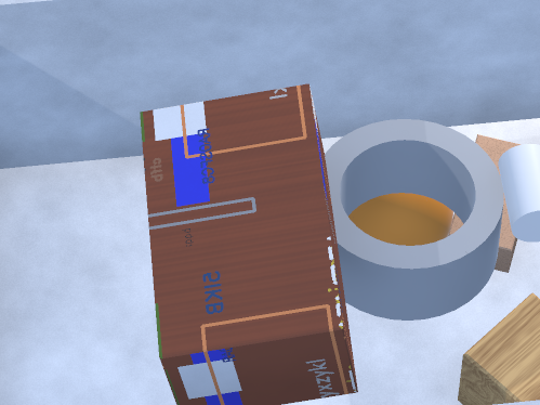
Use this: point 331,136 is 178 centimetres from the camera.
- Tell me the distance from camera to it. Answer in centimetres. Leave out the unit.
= 178
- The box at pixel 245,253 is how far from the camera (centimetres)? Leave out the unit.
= 144.8
